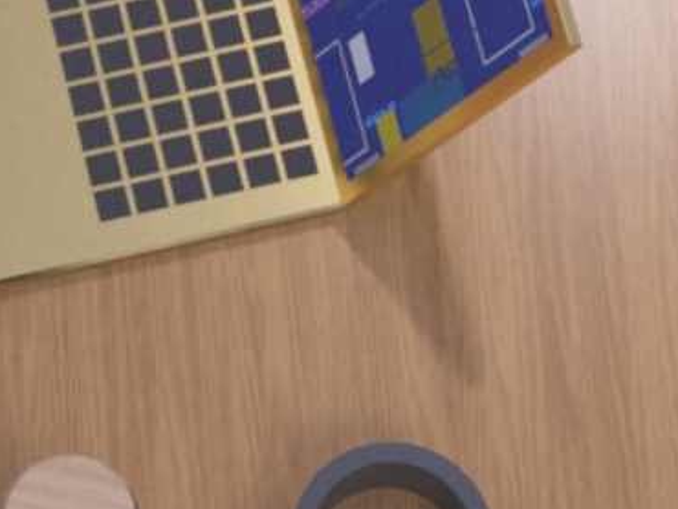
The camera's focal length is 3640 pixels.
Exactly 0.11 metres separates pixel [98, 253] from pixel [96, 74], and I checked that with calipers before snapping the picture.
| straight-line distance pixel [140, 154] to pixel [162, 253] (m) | 0.06 |
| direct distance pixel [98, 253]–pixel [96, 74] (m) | 0.11 |
